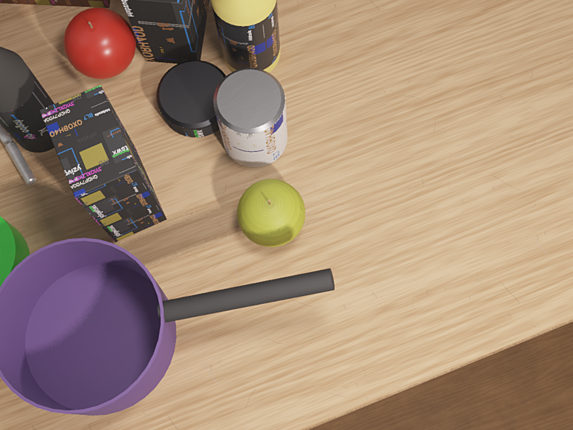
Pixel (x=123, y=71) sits 97 centimeters from the camera.
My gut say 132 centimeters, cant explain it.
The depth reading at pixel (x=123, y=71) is 97 centimeters.
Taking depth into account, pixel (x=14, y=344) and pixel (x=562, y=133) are 65 centimeters apart.
